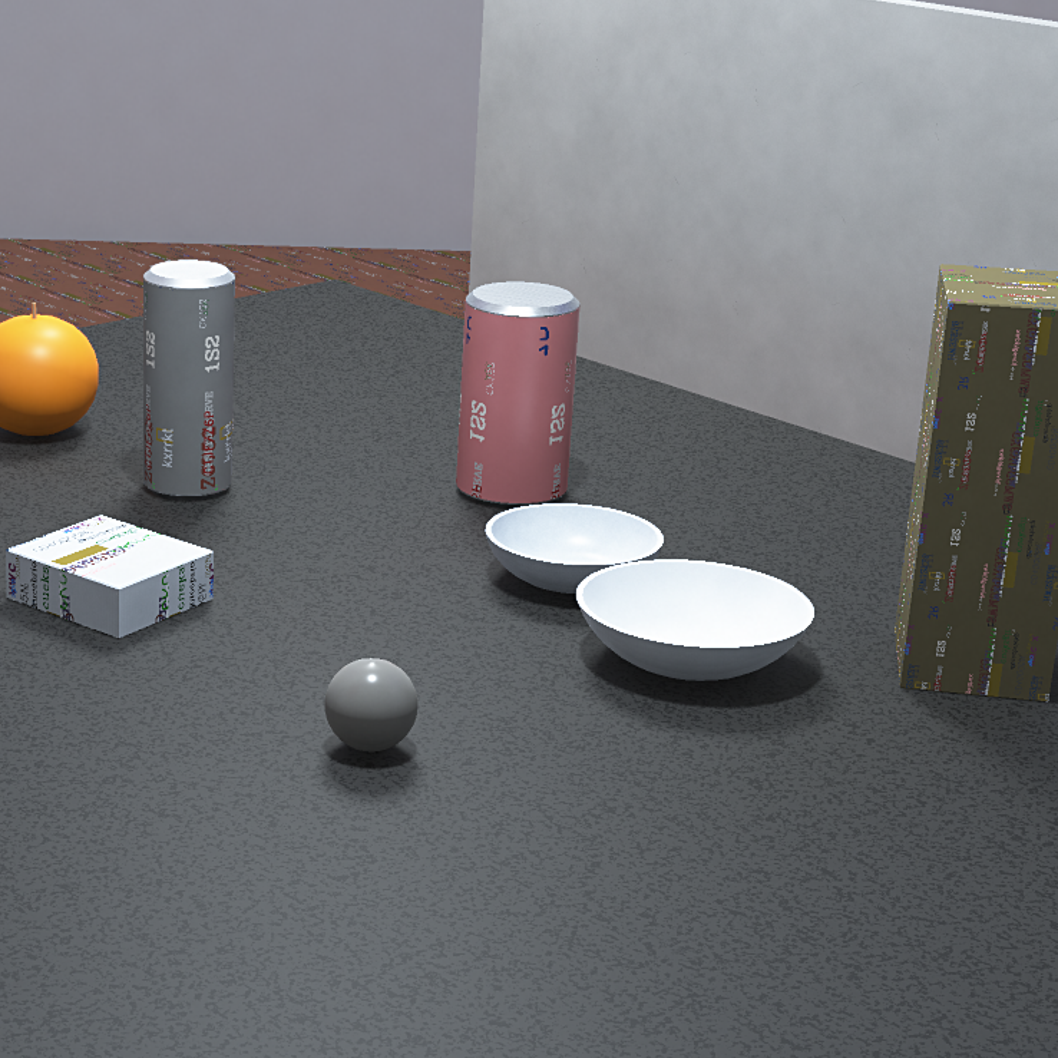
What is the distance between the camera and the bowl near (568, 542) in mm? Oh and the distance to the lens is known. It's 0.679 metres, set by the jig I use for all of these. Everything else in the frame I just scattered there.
679 mm
